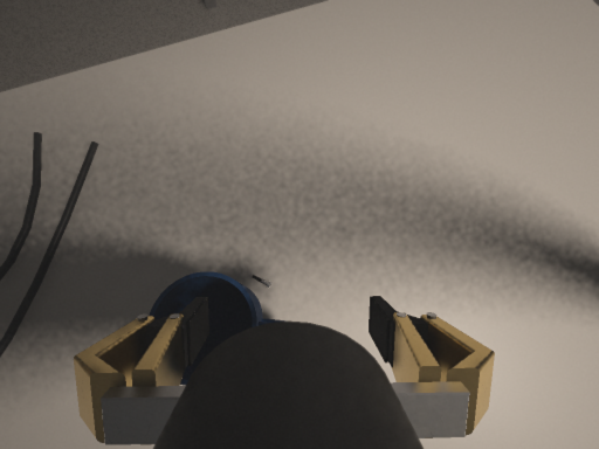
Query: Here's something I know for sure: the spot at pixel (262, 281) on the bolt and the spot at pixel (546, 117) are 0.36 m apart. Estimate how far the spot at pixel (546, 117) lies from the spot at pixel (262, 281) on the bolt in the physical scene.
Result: 0.36 m.
